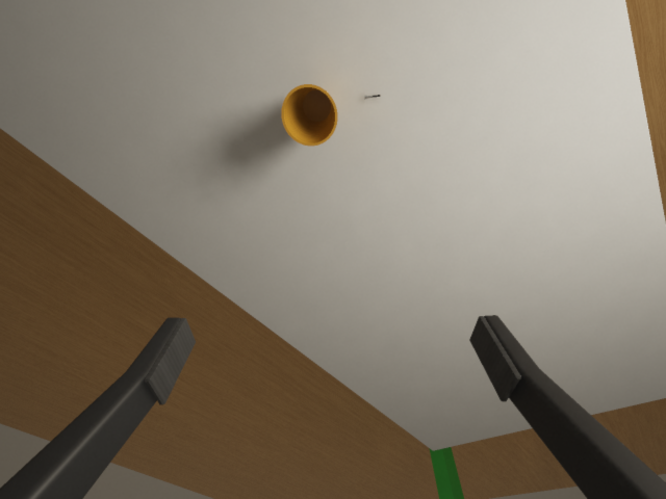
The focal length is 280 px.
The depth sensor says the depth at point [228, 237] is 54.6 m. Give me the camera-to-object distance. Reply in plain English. Roughly 54.6 cm. The 54.6 m figure must have the wrong number or unit.
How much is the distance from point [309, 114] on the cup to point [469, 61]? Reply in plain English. About 22.5 cm, straight-line.
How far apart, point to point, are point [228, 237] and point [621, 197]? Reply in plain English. Around 69.3 cm.
